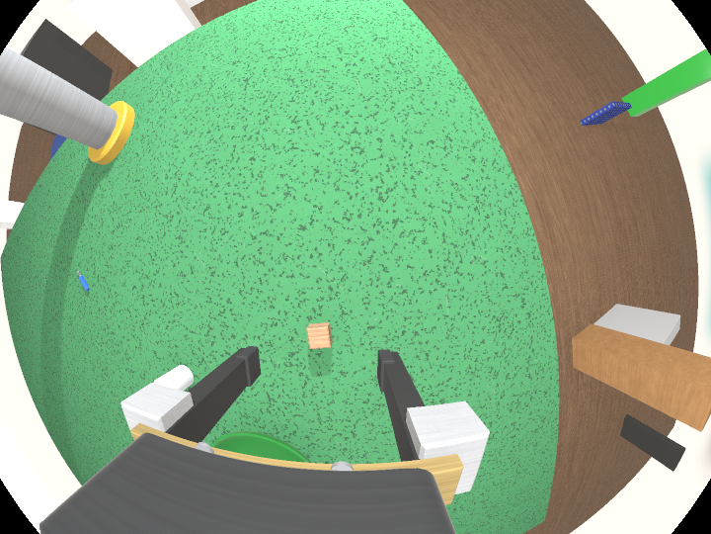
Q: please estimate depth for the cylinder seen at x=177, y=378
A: Around 190 mm.
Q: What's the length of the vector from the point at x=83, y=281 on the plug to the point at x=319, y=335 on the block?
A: Around 338 mm.
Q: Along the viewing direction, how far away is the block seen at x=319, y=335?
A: Around 195 mm.
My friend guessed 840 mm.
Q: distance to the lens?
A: Around 195 mm.
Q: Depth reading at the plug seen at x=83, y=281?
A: Around 205 mm.
